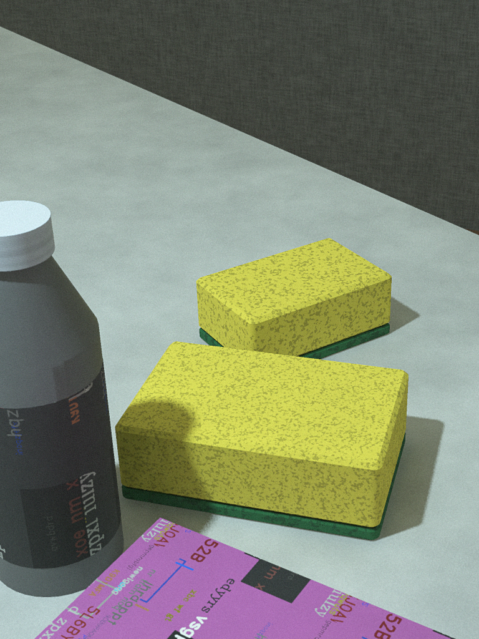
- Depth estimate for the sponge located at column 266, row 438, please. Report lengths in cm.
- 44 centimetres
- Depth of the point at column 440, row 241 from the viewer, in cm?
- 68.3 centimetres
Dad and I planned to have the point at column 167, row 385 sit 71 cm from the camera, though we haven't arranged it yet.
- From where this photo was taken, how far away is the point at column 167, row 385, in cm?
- 47.7 centimetres
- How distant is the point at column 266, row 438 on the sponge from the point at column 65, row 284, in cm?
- 11.3 centimetres
